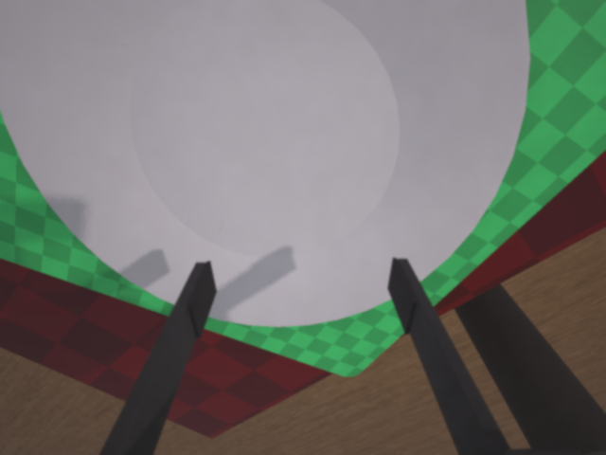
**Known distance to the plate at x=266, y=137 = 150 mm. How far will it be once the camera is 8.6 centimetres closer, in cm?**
6.4 centimetres

